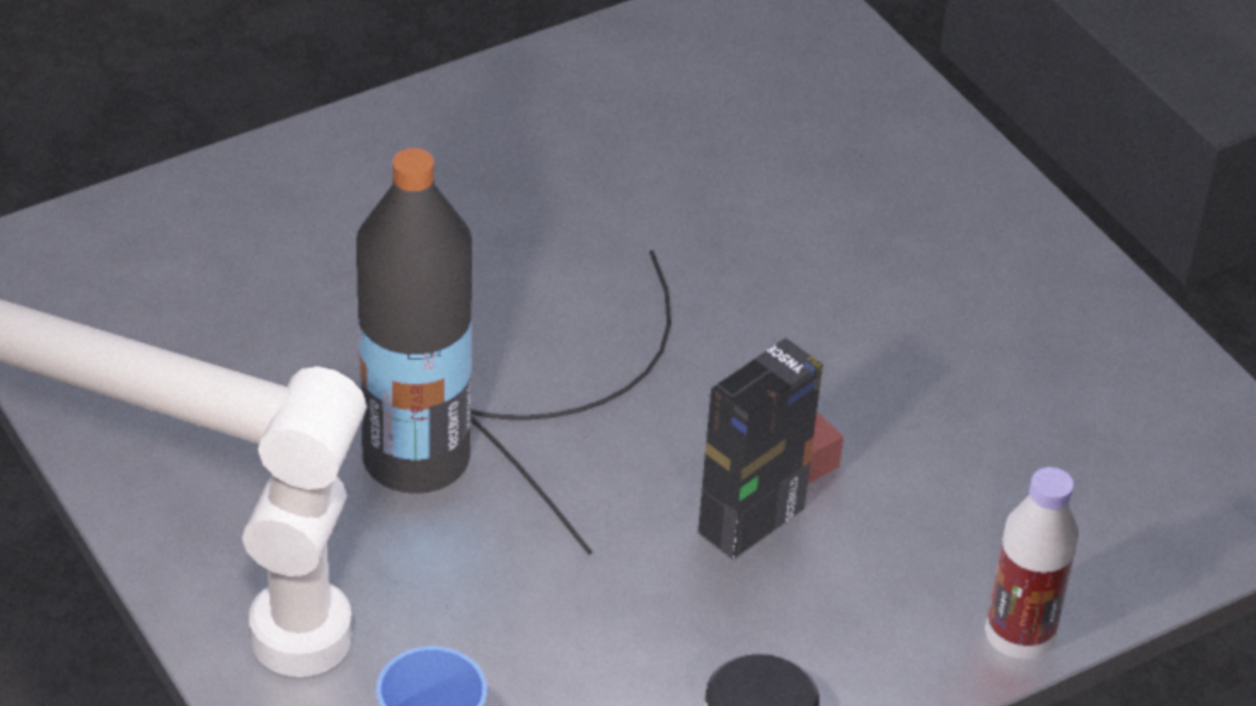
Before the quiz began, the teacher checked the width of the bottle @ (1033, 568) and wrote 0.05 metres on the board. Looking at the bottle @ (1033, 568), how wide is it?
0.05 metres
